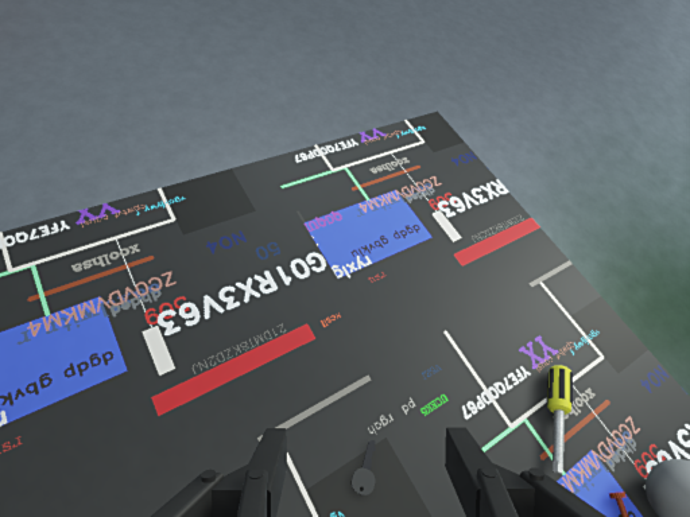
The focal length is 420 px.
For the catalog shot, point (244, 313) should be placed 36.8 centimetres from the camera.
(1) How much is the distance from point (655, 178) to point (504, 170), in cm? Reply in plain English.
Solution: Between point (655, 178) and point (504, 170), the distance is 86.6 centimetres.
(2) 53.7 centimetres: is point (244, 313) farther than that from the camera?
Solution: no
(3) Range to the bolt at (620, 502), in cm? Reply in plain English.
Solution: The bolt at (620, 502) is at a depth of 41.9 centimetres.
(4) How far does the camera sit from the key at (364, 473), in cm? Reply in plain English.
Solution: The key at (364, 473) is at a depth of 39.3 centimetres.
